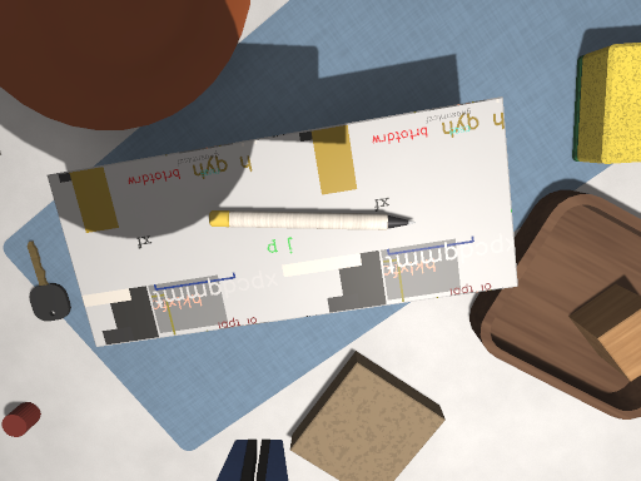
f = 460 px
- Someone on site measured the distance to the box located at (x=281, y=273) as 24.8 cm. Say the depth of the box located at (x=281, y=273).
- 24.8 cm
